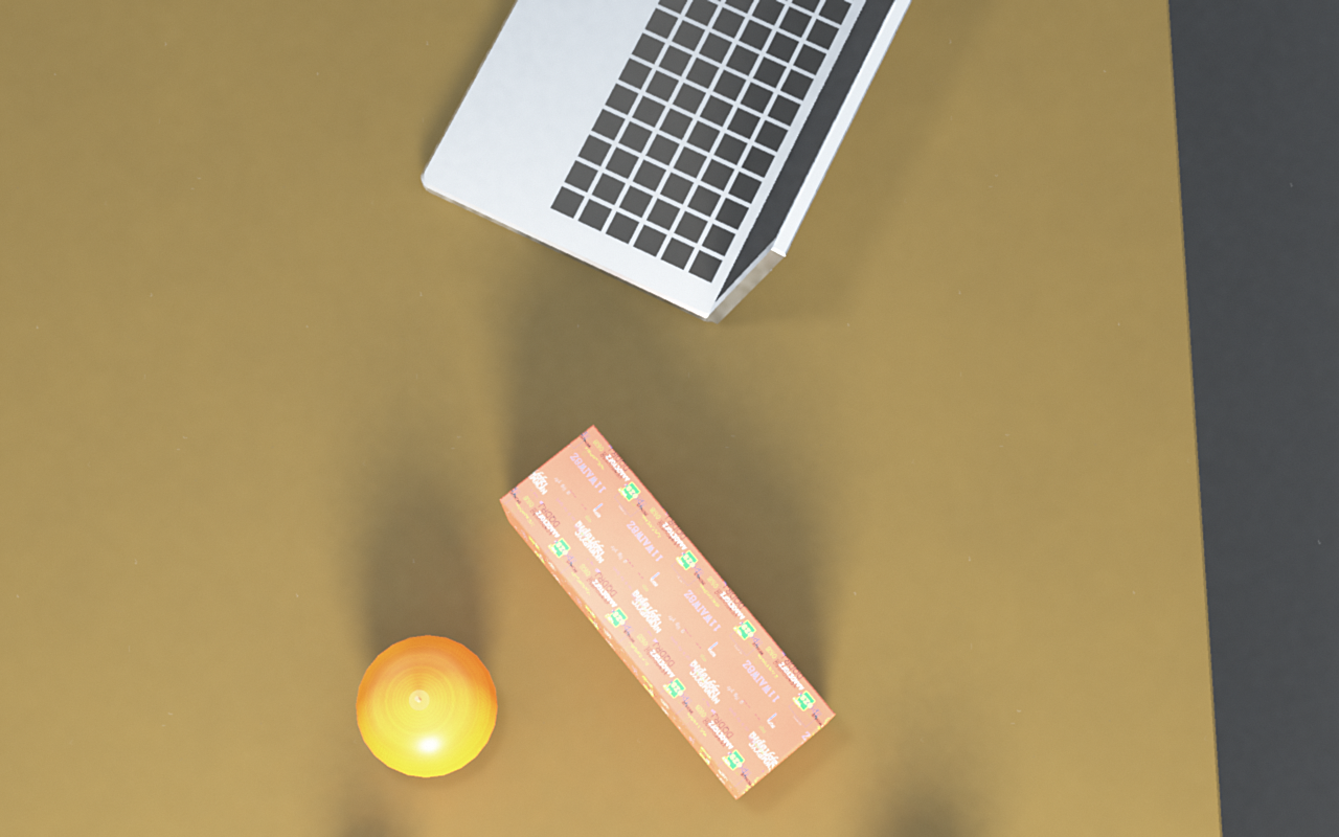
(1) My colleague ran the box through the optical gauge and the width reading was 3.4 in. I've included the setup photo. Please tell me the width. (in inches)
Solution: From what you told me, 3.4 in.
